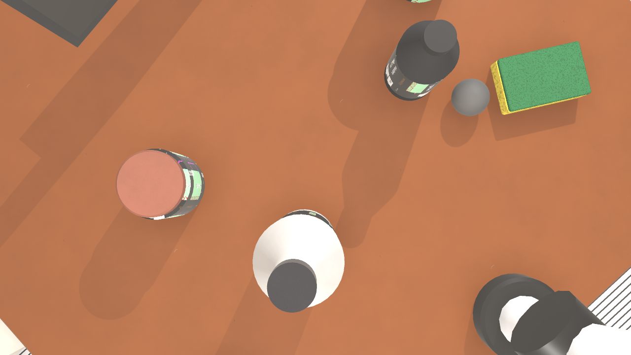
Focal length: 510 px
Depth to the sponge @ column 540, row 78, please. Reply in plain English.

The sponge @ column 540, row 78 has a depth from the camera of 58.4 cm.

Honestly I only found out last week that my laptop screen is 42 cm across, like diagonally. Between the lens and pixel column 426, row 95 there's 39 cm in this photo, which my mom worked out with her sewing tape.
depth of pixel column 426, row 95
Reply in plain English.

The distance from the camera to pixel column 426, row 95 is 39 cm.

